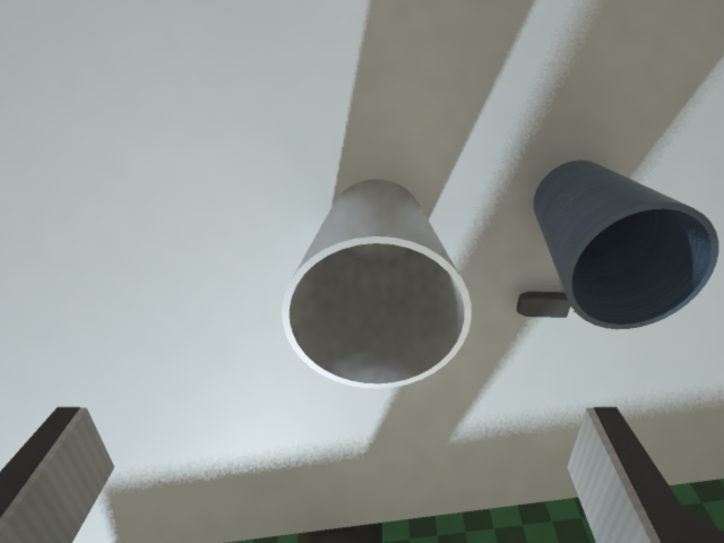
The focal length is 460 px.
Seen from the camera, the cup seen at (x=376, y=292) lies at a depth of 27 cm.
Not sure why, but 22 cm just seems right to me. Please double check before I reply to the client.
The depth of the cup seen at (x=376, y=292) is 27 cm.
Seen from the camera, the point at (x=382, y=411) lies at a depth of 37 cm.
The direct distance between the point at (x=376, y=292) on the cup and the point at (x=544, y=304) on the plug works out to 12 cm.
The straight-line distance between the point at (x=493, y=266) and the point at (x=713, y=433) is 27 cm.
